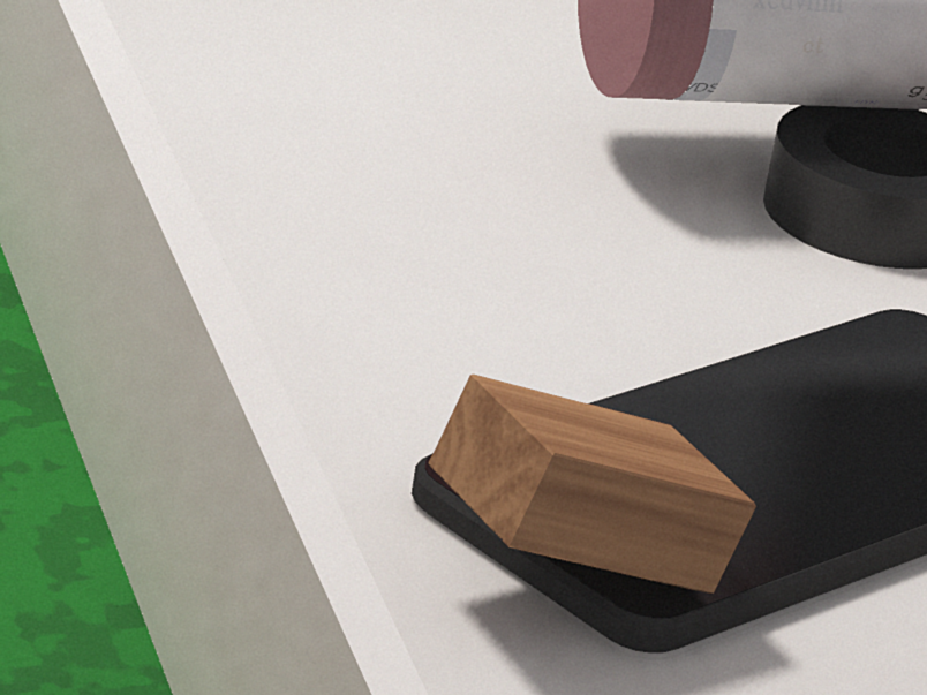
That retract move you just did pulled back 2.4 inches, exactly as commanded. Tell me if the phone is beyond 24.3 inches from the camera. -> yep
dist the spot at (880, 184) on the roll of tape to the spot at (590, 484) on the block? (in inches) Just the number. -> 8.5
